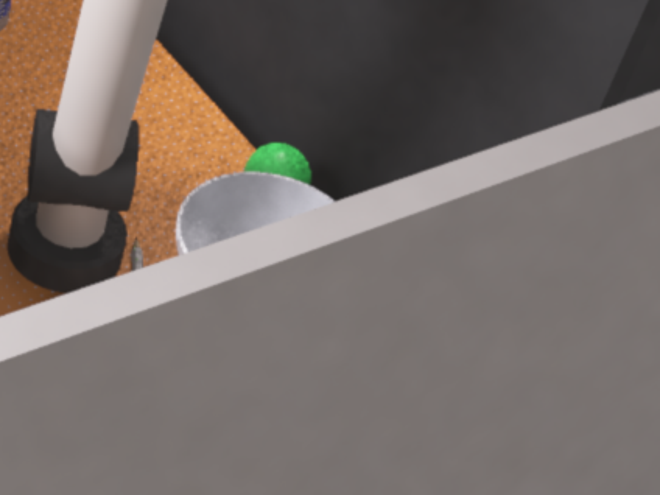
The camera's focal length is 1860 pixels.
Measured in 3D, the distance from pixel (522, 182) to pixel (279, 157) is 69 cm.
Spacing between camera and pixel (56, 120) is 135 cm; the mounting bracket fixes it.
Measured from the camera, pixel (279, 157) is 153 cm away.
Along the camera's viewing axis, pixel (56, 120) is 135 cm out.
